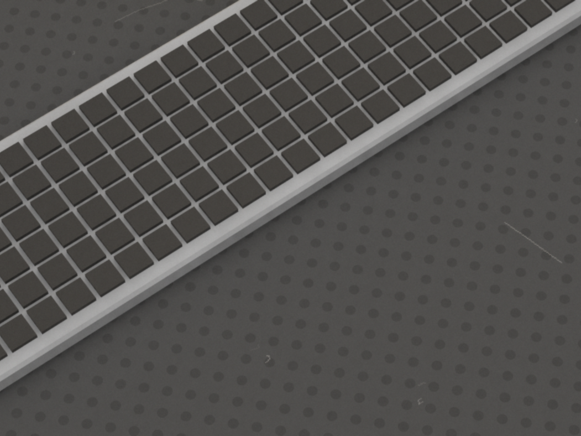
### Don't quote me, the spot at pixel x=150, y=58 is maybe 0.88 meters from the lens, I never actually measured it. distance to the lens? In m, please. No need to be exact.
1.14 meters.

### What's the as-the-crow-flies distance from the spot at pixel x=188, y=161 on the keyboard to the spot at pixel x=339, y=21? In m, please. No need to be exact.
0.13 meters.

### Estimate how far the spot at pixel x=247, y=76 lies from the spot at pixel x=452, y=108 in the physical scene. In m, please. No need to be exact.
0.12 meters.

